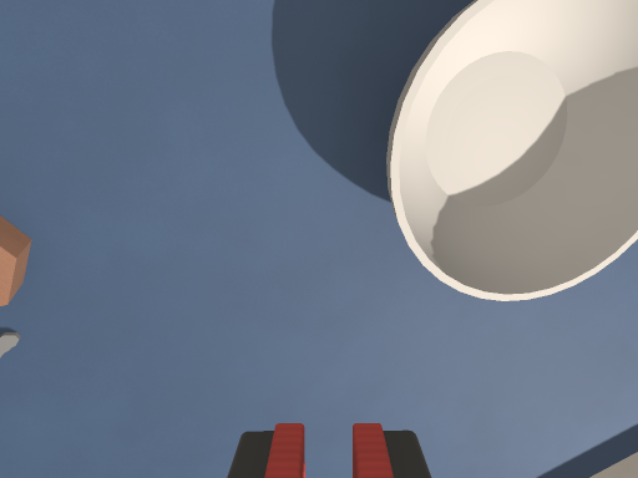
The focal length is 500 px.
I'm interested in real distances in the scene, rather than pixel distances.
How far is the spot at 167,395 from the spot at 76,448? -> 1.9 inches.
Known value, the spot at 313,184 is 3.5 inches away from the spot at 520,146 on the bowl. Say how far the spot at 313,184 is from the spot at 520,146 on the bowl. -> 3.5 inches.
